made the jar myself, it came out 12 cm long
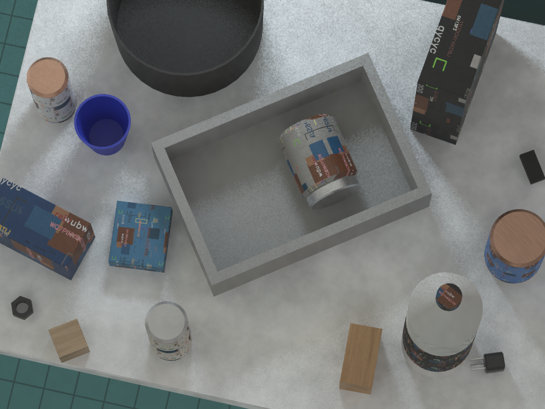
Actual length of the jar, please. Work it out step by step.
Physical span ≈ 12.0 cm (given)
There's nothing to calculate: the length is 12.0 cm.
